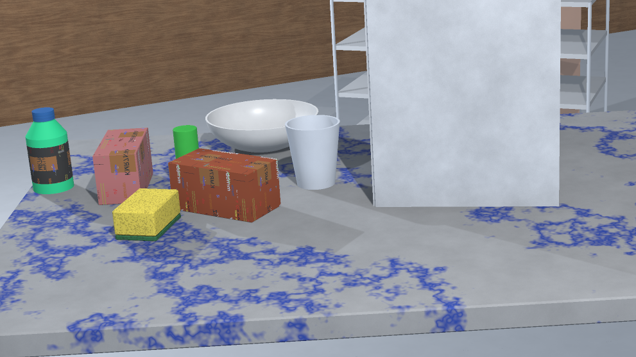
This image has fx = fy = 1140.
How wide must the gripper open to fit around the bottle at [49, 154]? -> 0.06 m
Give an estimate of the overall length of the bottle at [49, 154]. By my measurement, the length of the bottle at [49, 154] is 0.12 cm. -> That 0.12 cm doesn't fit this picture. I'd estimate 0.12 m.
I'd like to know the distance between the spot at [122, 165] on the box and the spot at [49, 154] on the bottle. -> 0.13 m
